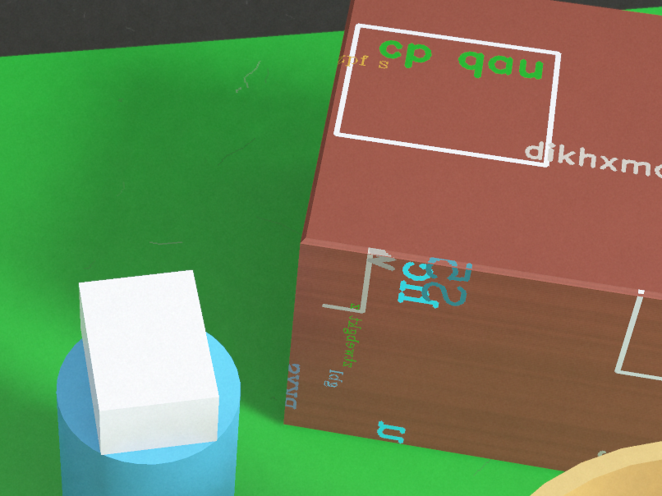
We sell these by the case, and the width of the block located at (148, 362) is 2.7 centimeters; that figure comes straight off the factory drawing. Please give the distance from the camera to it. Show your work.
Physical span = 2.7 cm (as stated)
Edge pixels: (88, 371), (209, 352)
Span in pixels = sqrt((209 - 88)**2 + (371 - 352)**2) = 122 px
Focal length ~ 2000 px
Depth = focal length * physical span / span in pixels = 2000 * 2.7 / 122 = 44.3 cm
